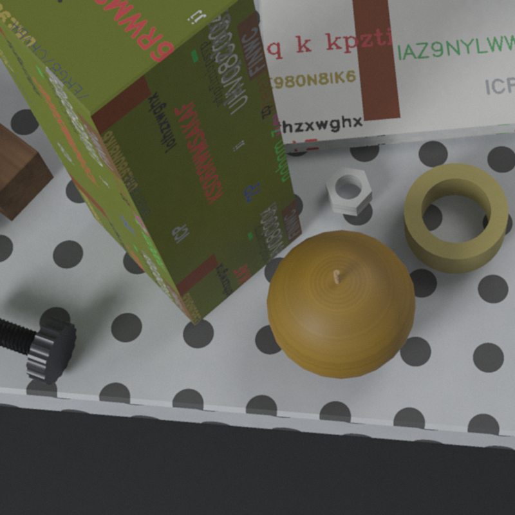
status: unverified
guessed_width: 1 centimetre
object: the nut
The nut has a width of 2 centimetres.
